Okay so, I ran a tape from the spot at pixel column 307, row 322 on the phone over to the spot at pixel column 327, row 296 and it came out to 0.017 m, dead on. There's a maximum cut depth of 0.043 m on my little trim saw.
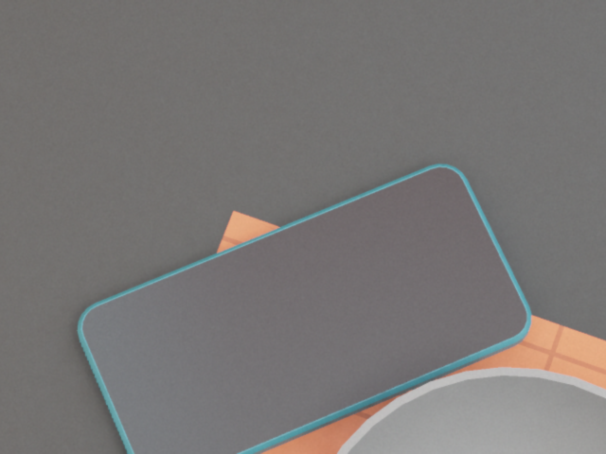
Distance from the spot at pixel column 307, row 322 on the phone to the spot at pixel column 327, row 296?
0.017 m
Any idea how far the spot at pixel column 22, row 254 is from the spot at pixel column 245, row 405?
~0.144 m
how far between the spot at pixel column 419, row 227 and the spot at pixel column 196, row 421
~0.153 m
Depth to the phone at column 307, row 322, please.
~1.285 m
